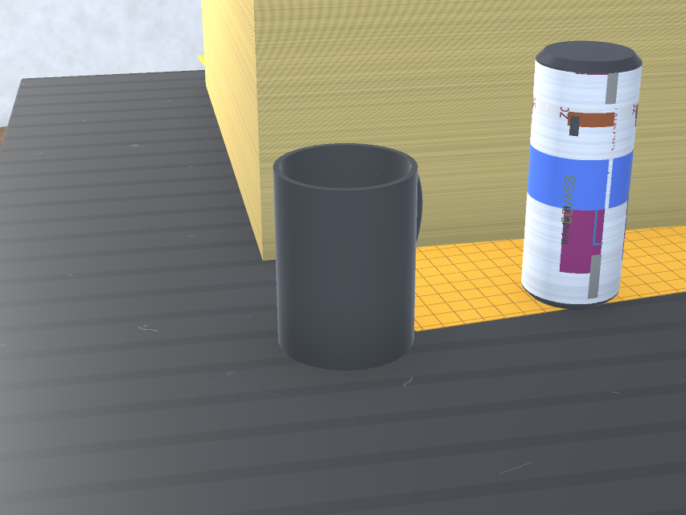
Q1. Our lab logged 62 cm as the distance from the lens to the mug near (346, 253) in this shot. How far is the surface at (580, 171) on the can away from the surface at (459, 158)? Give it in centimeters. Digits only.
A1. 12.9

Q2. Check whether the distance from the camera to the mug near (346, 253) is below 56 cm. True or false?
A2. false

